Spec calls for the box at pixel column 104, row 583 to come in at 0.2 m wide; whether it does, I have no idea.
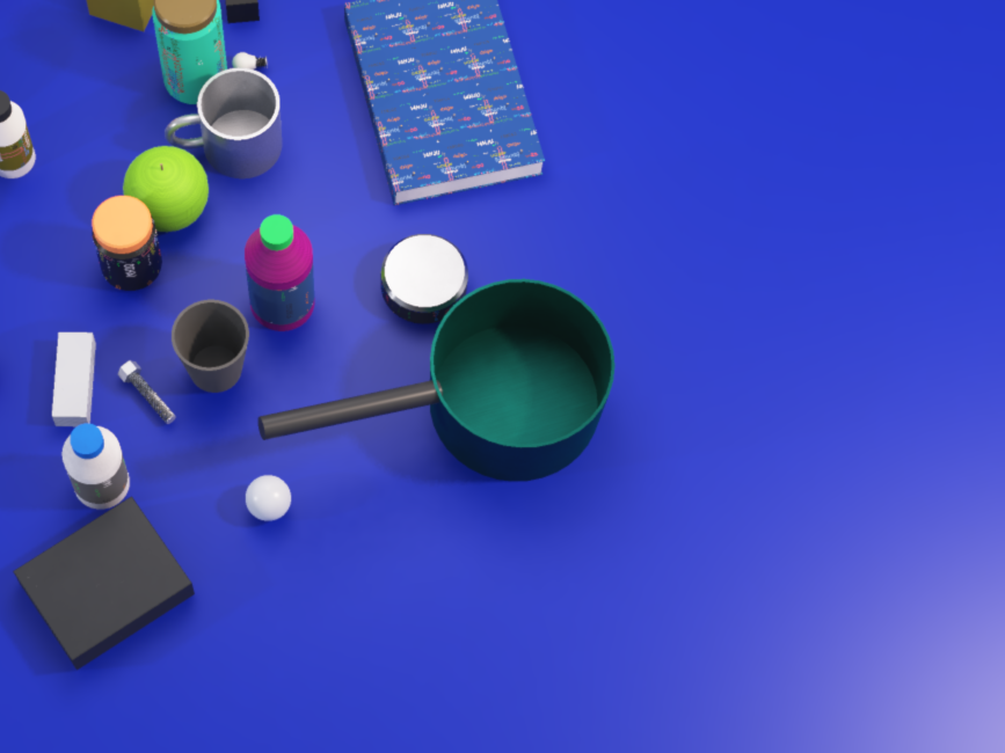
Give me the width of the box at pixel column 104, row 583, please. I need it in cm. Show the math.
Depth ~ 183.0 cm
Endpoints: (44, 621), (163, 544)
Span in pixels = sqrt((163 - 44)**2 + (621 - 544)**2) = 142 px
Focal length ~ 1980 px
Actual span = depth * span in pixels / focal length = 183.0 * 142 / 1980 = 13.1 cm
